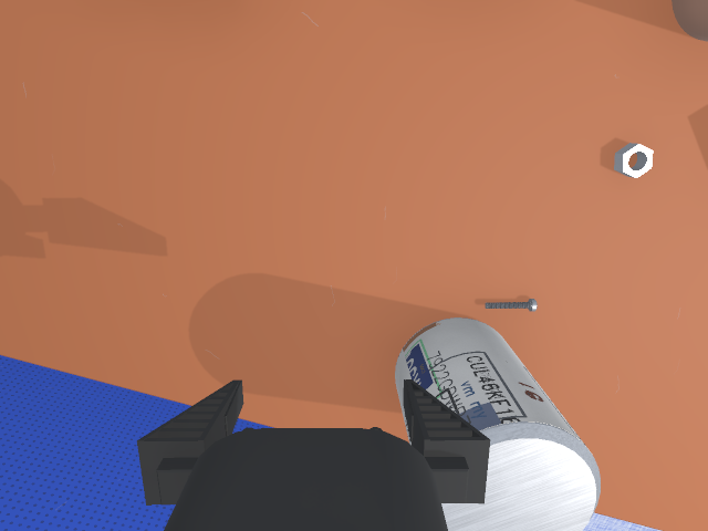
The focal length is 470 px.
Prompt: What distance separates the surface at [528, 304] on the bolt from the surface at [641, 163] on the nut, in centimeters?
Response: 9.9 centimetres

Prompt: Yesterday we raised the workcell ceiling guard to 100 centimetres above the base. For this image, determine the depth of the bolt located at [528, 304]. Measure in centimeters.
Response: 28 centimetres

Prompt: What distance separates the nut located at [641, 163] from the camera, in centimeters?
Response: 25.8 centimetres

